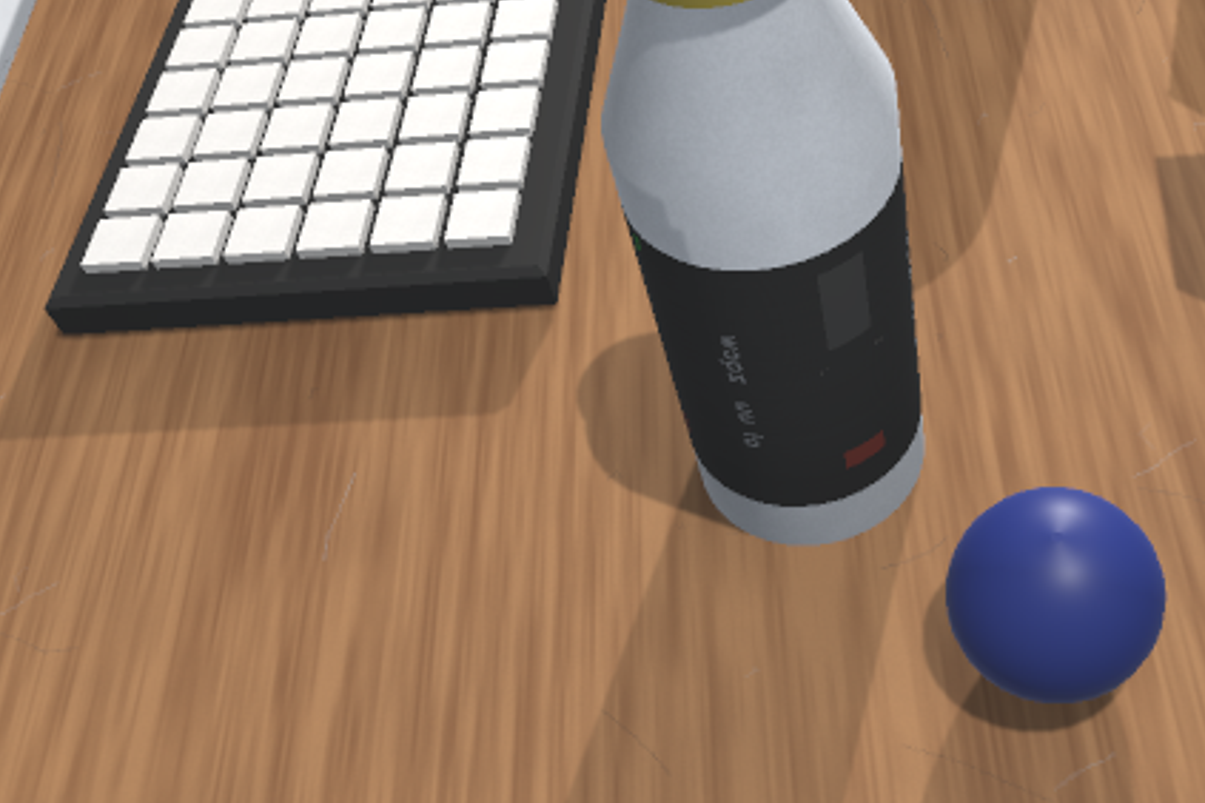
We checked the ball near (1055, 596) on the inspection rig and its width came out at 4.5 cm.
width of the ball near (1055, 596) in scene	4.5 cm
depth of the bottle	27 cm
